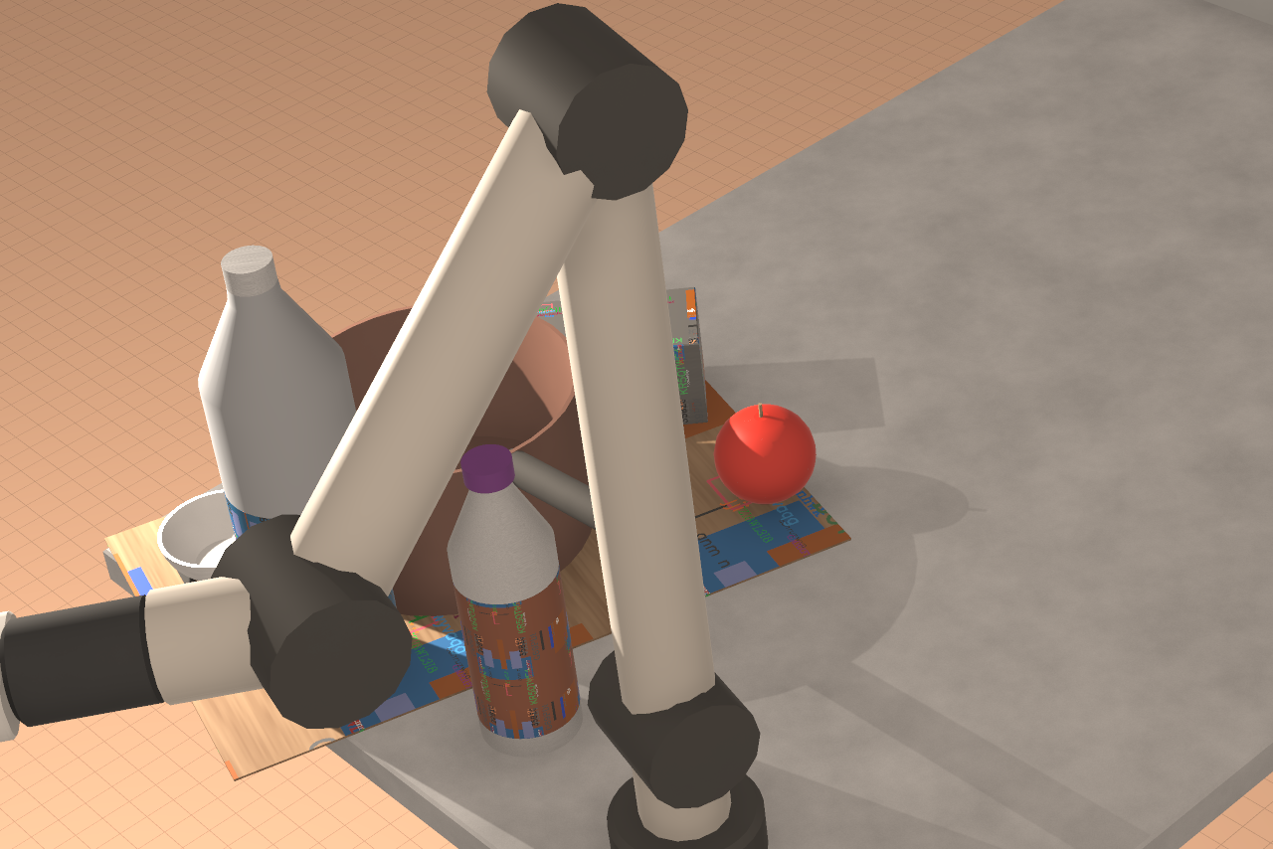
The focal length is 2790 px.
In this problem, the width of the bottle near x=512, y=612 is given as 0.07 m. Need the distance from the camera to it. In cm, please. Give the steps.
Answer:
True size = 7.0 cm (your figure)
Opposite edges: (457, 609), (562, 591)
Size in the image = √((562 − 457)² + (609 − 591)²) = 107 px
Distance from the camera = focal length × true size ÷ size in the image = 2790 × 7.0 ÷ 107 = 182.5 cm
